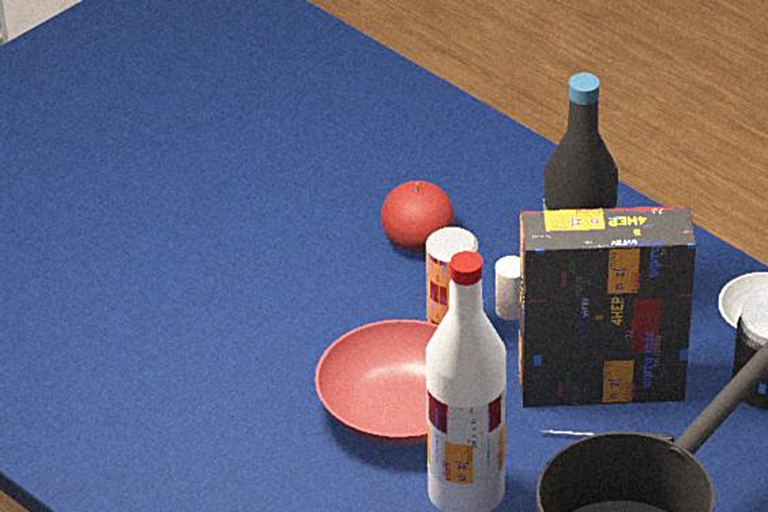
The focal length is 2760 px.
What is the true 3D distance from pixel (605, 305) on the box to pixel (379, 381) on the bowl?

0.27 metres

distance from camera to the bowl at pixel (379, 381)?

2.86 metres

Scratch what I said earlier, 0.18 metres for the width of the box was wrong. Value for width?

0.17 metres

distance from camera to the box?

2.76 metres

